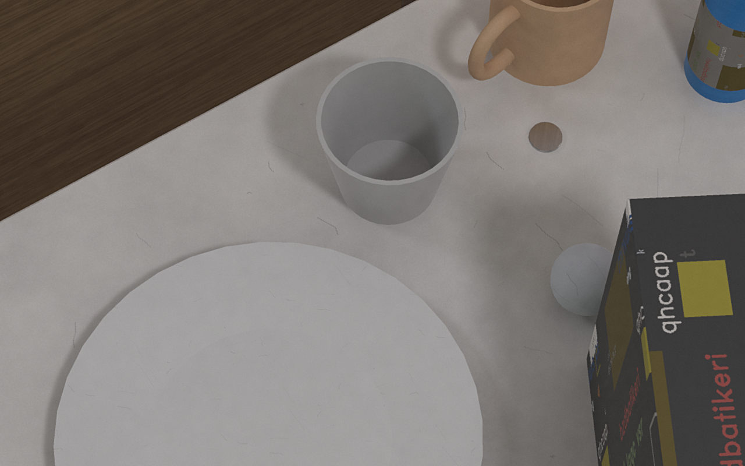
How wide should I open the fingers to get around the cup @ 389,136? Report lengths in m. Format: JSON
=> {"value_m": 0.085}
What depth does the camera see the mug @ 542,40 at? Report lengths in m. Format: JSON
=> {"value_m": 1.195}
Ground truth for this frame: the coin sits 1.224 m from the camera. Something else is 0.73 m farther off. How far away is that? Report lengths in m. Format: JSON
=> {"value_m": 1.954}
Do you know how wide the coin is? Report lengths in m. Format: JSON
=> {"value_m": 0.021}
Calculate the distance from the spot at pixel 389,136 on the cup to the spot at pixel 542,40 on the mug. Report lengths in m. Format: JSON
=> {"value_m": 0.111}
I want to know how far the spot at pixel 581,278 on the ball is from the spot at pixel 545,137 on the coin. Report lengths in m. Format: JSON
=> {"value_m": 0.123}
